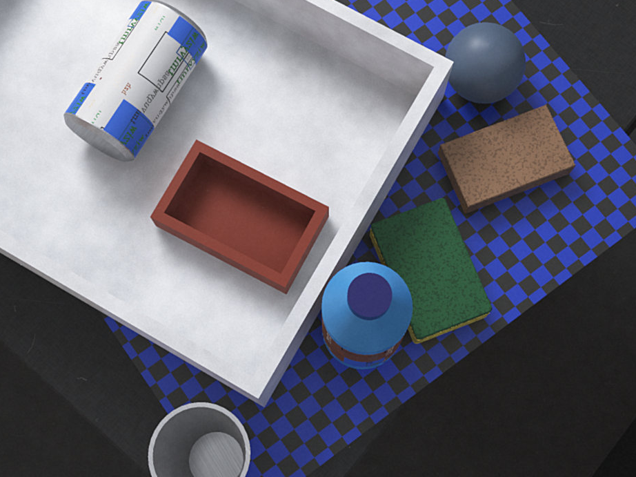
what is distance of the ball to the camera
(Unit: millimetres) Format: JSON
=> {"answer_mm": 816}
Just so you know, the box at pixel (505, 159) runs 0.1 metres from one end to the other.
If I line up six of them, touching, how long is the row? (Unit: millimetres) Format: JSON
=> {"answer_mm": 600}
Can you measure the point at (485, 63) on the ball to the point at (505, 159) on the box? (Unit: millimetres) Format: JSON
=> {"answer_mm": 81}
